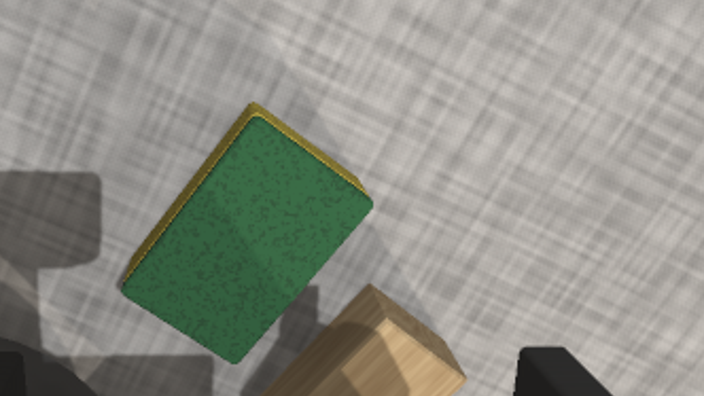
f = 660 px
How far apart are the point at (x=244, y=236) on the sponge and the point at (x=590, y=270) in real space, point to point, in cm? 16.1
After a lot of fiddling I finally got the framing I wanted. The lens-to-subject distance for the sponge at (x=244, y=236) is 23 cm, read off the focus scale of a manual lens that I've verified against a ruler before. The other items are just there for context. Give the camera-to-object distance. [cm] 23
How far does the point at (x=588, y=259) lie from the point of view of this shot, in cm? 29.4
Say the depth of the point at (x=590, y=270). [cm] 29.6
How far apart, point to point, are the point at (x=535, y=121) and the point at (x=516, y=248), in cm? 5.3
